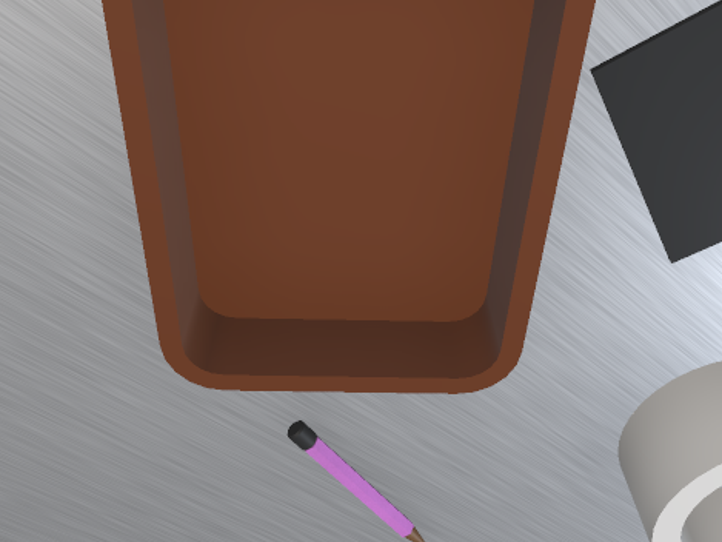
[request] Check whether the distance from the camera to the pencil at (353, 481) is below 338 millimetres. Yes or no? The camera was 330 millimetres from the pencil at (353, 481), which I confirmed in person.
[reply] Yes
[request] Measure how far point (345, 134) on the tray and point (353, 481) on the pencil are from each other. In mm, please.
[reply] 168 millimetres
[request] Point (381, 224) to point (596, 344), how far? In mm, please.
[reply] 107 millimetres
